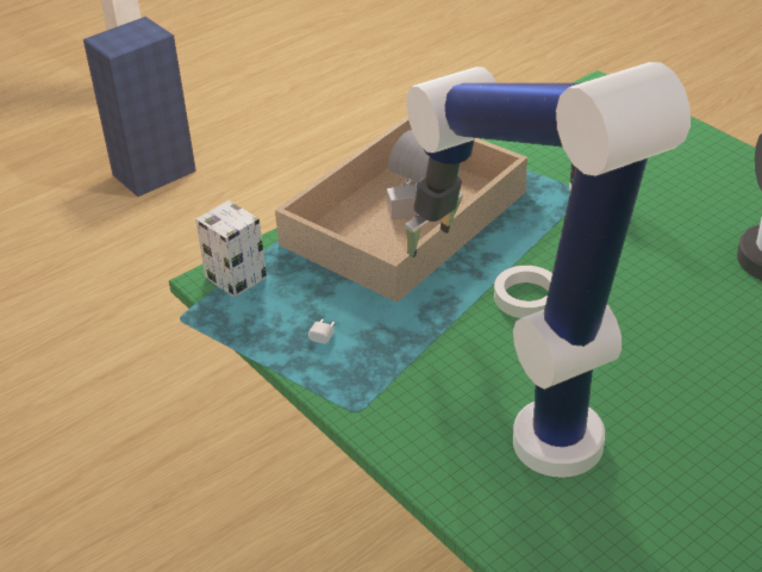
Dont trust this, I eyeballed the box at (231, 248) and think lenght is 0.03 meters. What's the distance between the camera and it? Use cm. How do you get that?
Real span ~ 15.0 cm
Edges: (224, 202), (239, 293)
Span in pixels = sqrt((239 - 224)**2 + (293 - 202)**2) = 92 px
Focal length ~ 1190 px
Depth = focal length * real span / span in pixels = 1190 * 15.0 / 92 = 194.0 cm
